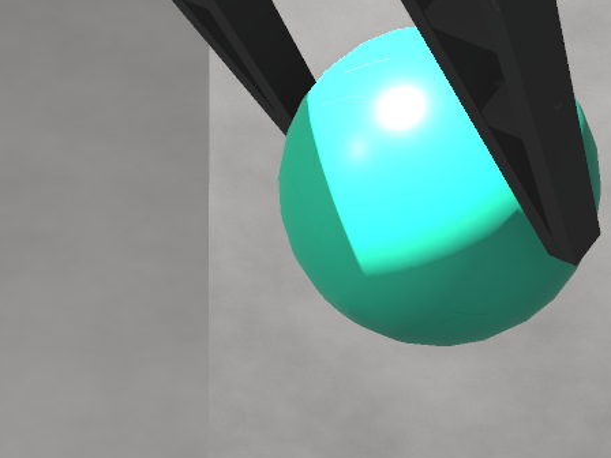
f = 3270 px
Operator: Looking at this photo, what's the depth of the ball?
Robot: 0.39m
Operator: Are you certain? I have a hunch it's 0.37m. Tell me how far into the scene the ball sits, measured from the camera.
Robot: 0.39m
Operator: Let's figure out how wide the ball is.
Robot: 0.04m
